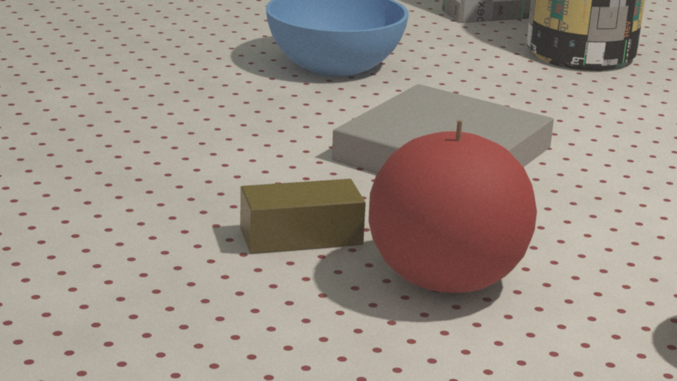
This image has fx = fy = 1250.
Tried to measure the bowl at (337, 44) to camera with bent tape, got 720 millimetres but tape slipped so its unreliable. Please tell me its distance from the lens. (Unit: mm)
About 866 millimetres from the camera.

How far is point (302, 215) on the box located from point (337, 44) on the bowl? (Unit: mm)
Close to 246 millimetres.

